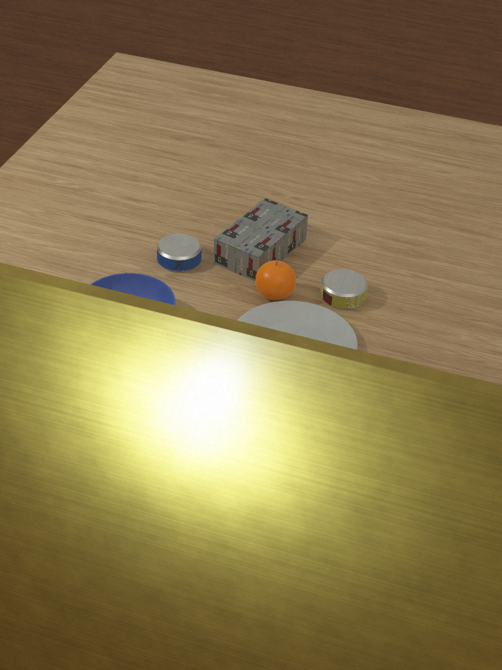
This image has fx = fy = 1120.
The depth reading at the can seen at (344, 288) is 203 cm.
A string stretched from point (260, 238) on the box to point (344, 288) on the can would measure 19 cm.
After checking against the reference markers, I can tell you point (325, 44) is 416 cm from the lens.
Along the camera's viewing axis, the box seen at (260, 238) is 197 cm out.
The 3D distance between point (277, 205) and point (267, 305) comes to 25 cm.
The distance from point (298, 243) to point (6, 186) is 59 cm.
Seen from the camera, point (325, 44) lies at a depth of 416 cm.
